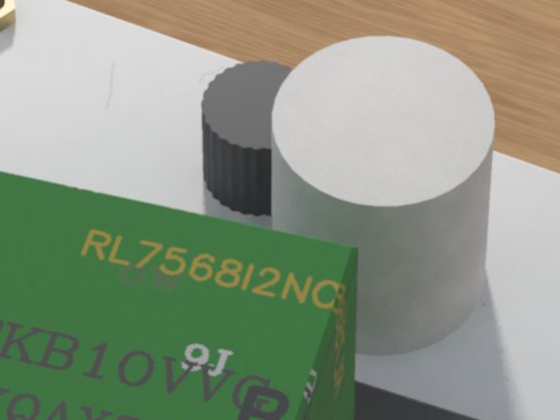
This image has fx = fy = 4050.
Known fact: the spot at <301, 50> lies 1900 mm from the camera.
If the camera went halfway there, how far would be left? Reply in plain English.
That comes to 950 mm.

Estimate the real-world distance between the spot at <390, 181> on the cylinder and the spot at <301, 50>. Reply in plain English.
1082 mm

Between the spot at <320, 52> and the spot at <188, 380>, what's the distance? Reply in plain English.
204 mm

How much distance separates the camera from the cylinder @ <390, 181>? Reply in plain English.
It's 820 mm away.

